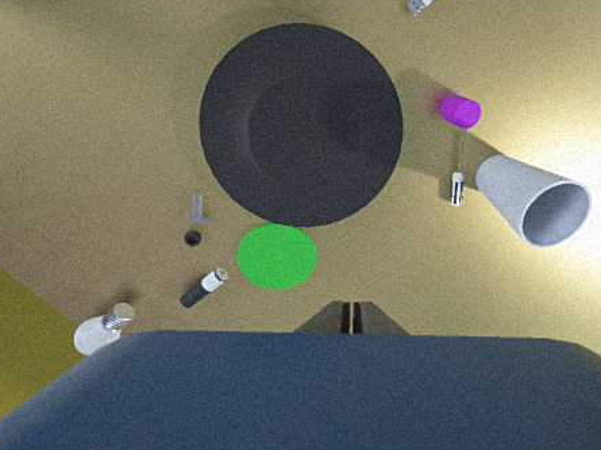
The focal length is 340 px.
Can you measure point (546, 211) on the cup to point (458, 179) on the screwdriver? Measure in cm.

10

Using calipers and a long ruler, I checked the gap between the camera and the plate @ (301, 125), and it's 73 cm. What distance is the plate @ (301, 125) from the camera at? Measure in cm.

73

